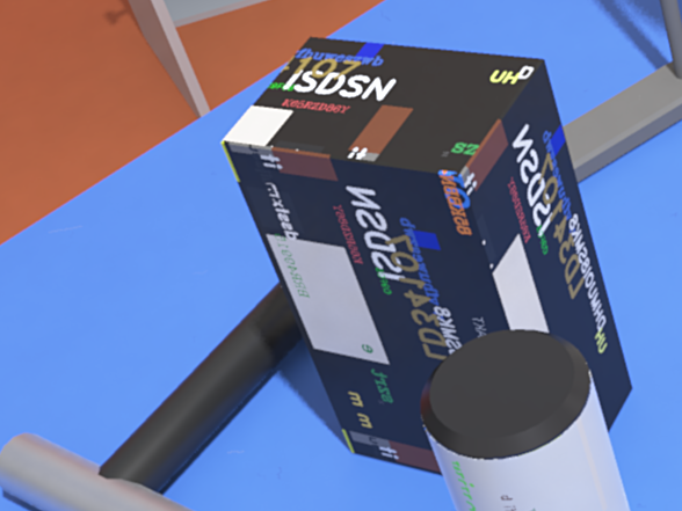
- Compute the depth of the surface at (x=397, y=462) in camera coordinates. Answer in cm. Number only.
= 70
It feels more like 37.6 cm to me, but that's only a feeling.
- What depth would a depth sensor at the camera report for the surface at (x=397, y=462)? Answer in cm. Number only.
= 70
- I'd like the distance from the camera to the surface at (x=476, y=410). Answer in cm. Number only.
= 52.2
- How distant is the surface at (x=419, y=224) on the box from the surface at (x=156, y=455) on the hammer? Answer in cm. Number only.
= 19
